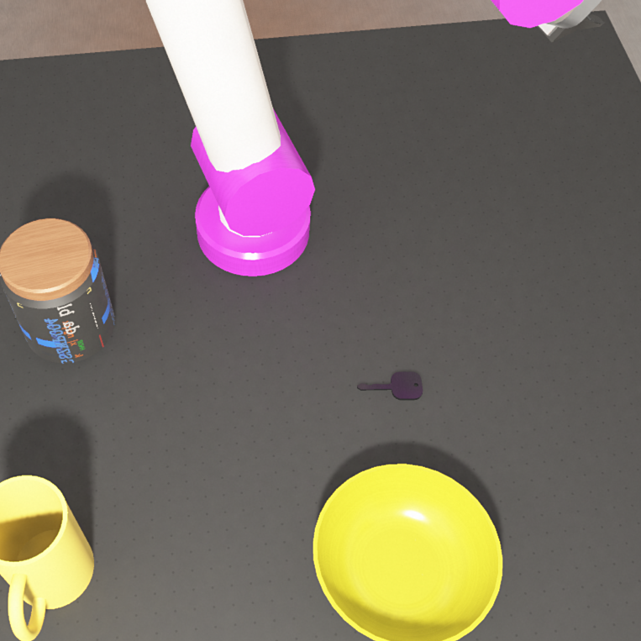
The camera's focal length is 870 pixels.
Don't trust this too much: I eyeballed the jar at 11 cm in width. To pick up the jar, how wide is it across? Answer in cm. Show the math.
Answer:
Distance from the camera ≈ 74.2 cm
Edges: (12, 310), (101, 270)
Apparent span = sqrt((101 - 12)^2 + (310 - 270)^2) = 98 px
Real span = distance from the camera * apparent span / focal length = 74.2 * 98 / 870 = 8.4 cm
